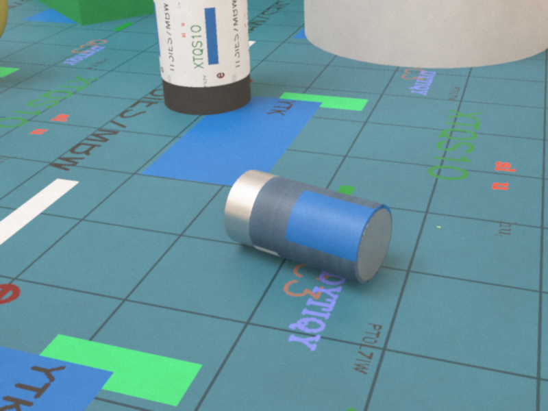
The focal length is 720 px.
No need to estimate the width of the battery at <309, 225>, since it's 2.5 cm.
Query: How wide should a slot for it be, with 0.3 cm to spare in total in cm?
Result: 2.8
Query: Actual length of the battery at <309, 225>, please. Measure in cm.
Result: 5.4
